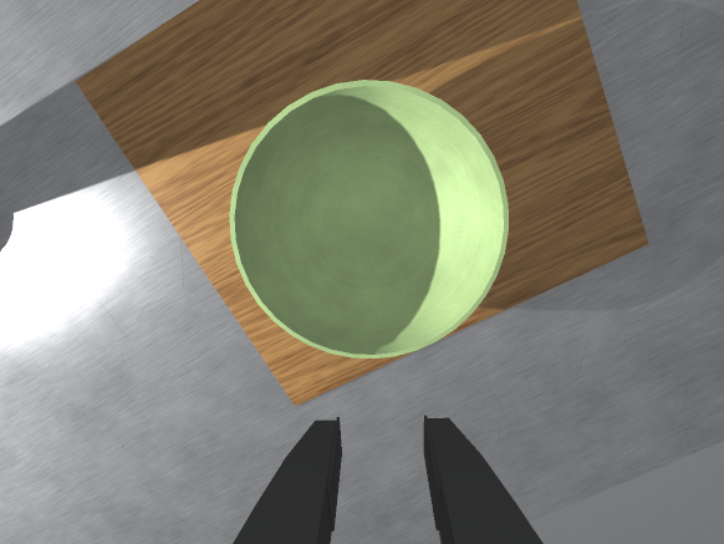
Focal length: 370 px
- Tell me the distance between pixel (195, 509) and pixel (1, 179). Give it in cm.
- The direct distance between pixel (195, 509) and pixel (1, 179) works out to 33.4 centimetres.
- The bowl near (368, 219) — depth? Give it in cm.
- The camera is separated from the bowl near (368, 219) by 27.9 centimetres.
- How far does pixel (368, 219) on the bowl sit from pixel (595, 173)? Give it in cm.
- Taking depth into account, pixel (368, 219) on the bowl and pixel (595, 173) are 17 centimetres apart.
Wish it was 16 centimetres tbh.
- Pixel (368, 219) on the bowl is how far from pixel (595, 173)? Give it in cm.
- The Euclidean distance from pixel (368, 219) on the bowl to pixel (595, 173) measures 17 centimetres.
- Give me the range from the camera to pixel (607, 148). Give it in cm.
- The range from the camera to pixel (607, 148) is 26.6 centimetres.
